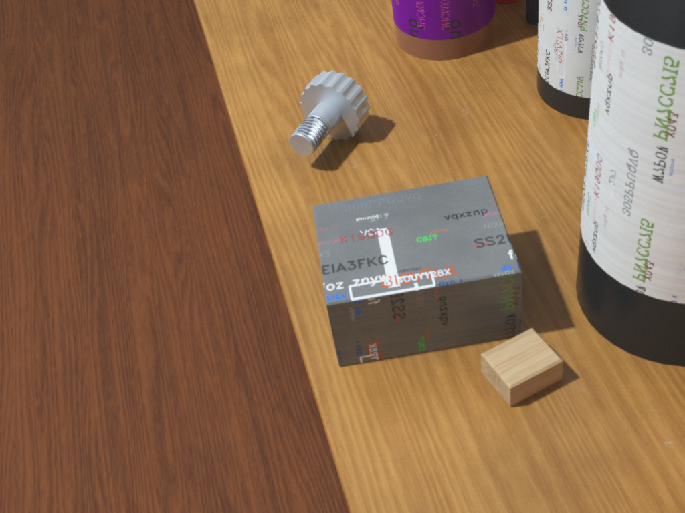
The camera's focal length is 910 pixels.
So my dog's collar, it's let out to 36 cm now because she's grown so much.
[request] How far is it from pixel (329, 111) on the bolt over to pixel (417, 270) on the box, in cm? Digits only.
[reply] 15.2
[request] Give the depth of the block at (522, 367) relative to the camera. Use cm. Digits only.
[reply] 38.3
